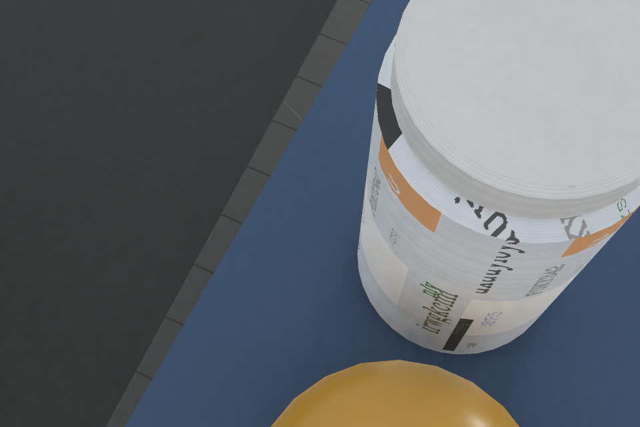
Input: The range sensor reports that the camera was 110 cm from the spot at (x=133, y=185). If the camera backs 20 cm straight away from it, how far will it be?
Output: 130 cm
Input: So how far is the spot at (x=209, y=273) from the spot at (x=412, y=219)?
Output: About 37.8 cm
